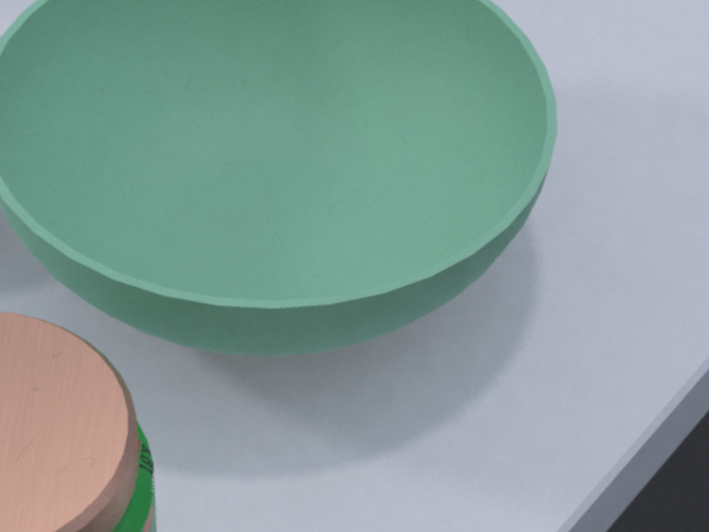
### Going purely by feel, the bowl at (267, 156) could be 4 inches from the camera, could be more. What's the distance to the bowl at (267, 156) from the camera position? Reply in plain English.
Roughly 28 inches.

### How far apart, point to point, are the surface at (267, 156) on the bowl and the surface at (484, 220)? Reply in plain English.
I'd say 3 inches.

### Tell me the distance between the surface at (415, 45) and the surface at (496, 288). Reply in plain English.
Close to 4 inches.

